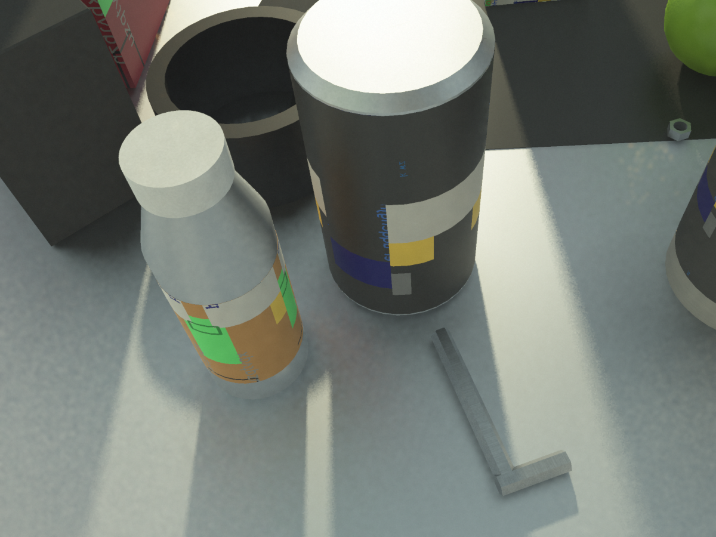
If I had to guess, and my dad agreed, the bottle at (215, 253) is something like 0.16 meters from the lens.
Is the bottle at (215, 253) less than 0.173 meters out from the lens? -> No.
